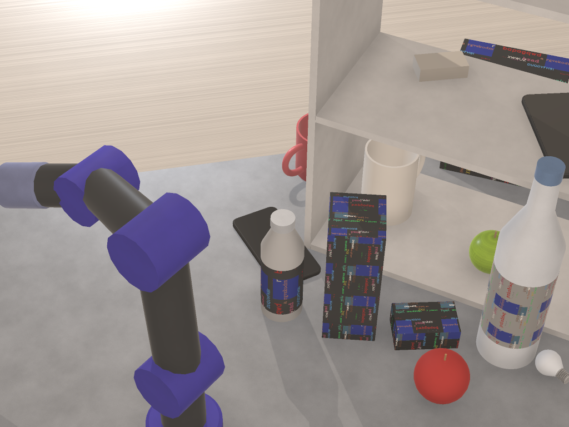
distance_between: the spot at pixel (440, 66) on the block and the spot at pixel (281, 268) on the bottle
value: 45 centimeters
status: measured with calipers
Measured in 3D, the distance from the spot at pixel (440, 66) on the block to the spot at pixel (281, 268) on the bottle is 45 centimeters.
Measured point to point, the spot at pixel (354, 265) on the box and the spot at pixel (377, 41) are 46 centimeters apart.
